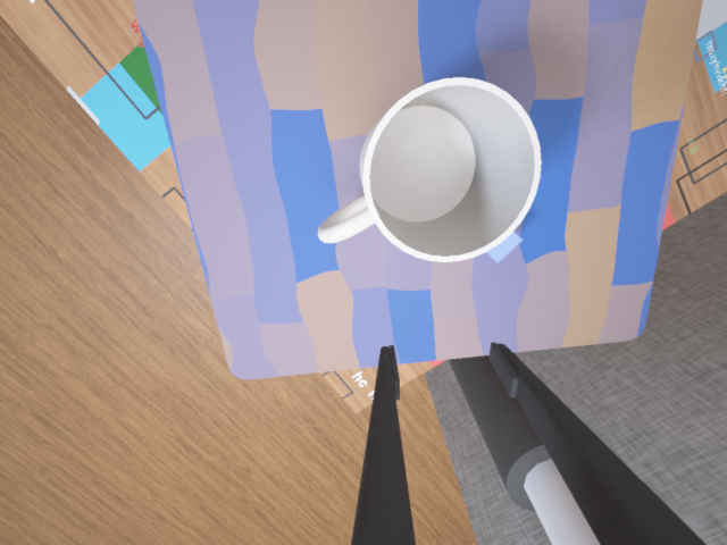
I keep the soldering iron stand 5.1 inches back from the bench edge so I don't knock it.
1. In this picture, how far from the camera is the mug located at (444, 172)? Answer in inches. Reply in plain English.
Measured from the camera, the mug located at (444, 172) is 10.4 inches away.
